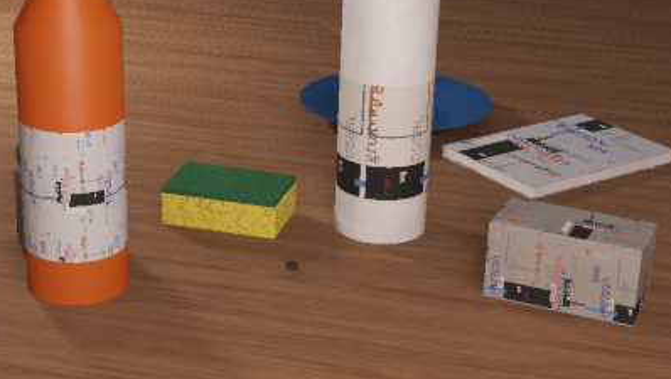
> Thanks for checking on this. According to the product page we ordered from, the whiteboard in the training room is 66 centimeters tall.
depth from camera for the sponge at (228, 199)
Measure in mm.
1363 millimeters
